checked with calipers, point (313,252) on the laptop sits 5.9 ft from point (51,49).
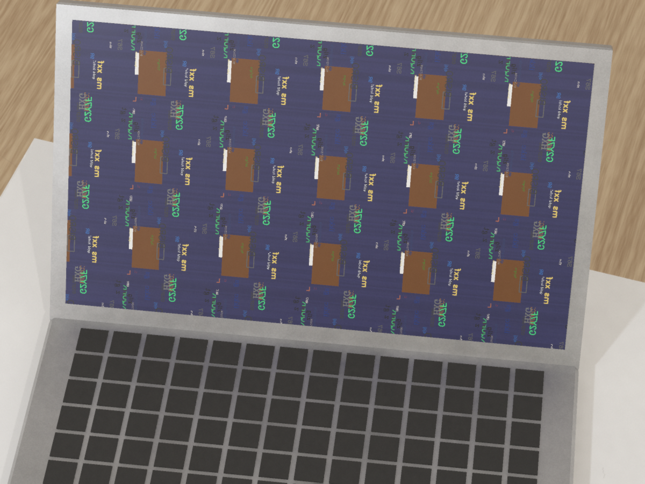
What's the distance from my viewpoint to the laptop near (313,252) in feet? 4.6
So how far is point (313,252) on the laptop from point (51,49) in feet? 5.9
